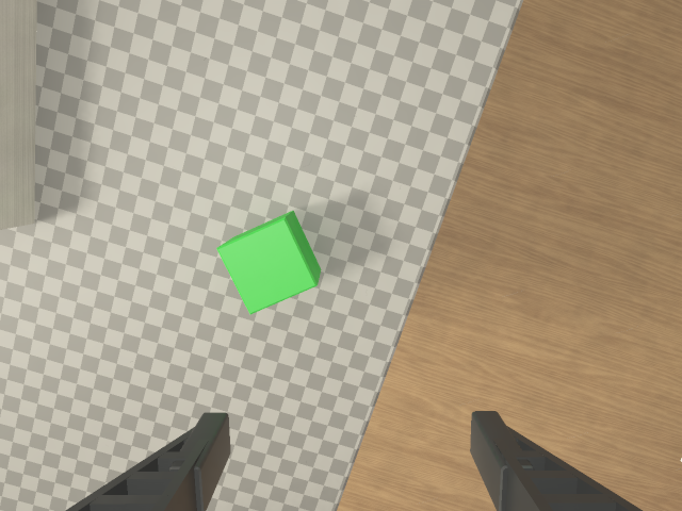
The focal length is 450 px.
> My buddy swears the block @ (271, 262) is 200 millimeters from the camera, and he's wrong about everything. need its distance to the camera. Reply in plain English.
The block @ (271, 262) is at a depth of 229 millimeters.
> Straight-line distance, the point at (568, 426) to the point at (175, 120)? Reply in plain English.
The Euclidean distance from the point at (568, 426) to the point at (175, 120) measures 1199 millimeters.
